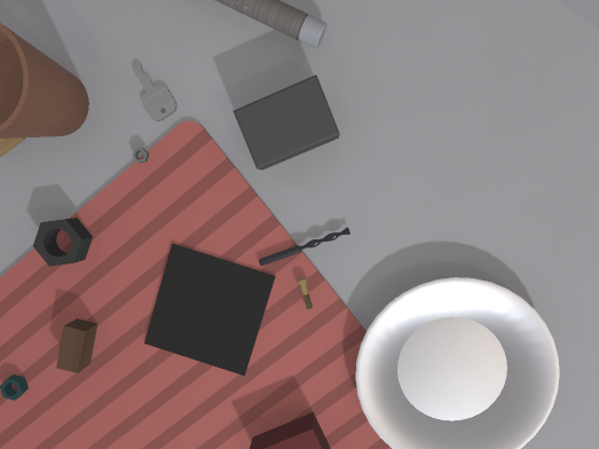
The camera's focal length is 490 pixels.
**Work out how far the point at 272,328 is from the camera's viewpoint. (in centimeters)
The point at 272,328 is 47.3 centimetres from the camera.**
47.3 centimetres

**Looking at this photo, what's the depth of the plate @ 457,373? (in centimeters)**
~46.1 centimetres

